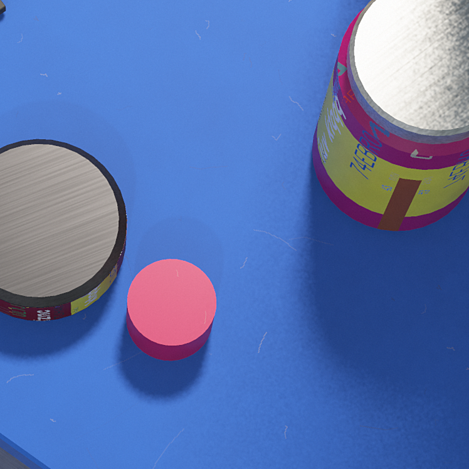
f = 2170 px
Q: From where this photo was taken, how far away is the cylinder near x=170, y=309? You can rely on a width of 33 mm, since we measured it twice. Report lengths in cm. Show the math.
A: Physical size ~ 3.3 cm, as given
Edges: (126, 307), (214, 312)
Size in the image = sqrt((214 - 126)**2 + (312 - 307)**2) = 88 px
Depth = focal length * physical size / size in the image = 2170 * 3.3 / 88 = 81.4 cm
